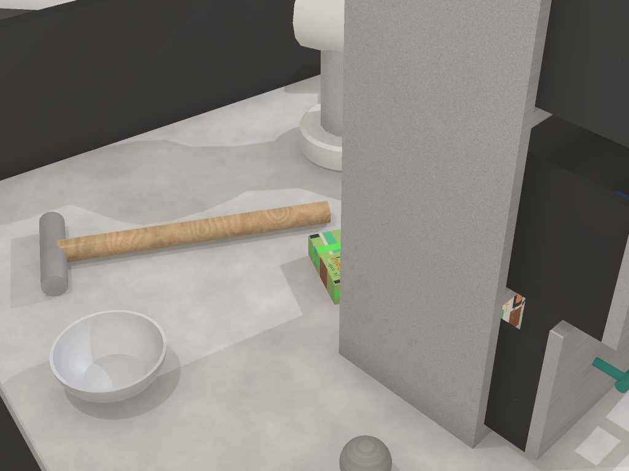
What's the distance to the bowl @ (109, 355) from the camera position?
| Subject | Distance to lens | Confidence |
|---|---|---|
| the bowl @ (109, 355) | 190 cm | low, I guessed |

89.9 cm

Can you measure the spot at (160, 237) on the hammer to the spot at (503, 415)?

41.4 cm

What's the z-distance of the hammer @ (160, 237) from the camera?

101.2 cm

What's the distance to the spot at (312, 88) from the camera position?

129.9 cm

